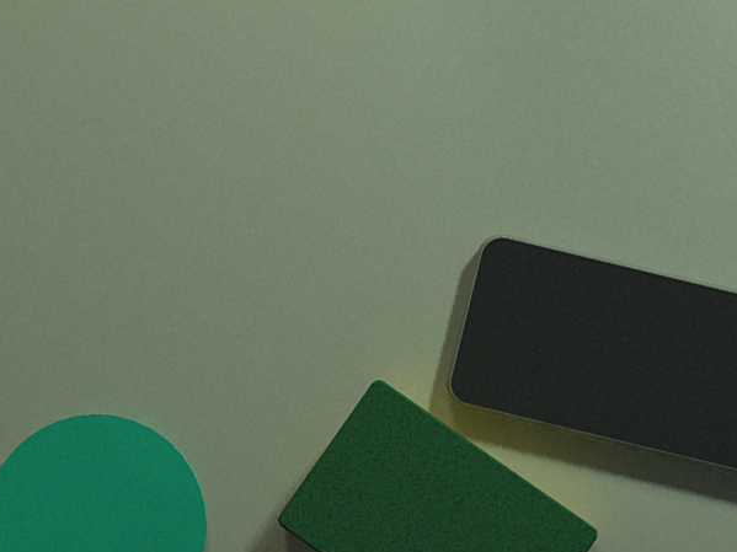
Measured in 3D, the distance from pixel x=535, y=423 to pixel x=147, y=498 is 16 cm.
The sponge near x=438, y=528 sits 98 cm from the camera.
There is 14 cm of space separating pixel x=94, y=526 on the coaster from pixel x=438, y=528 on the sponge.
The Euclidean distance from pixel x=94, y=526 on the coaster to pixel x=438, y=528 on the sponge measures 14 cm.
